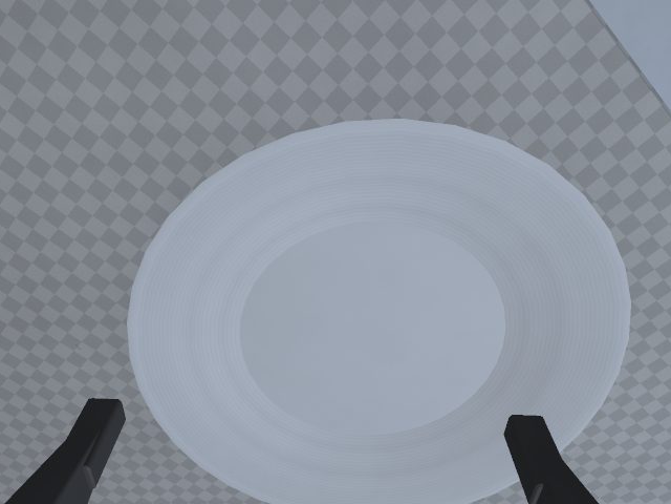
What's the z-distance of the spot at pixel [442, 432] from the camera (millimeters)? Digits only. 279
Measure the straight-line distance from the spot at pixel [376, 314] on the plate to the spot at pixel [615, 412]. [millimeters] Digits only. 153
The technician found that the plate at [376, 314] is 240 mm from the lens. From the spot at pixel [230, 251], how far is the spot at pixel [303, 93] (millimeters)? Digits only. 73
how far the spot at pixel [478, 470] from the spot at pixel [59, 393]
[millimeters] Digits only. 232
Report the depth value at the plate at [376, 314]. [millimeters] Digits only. 240
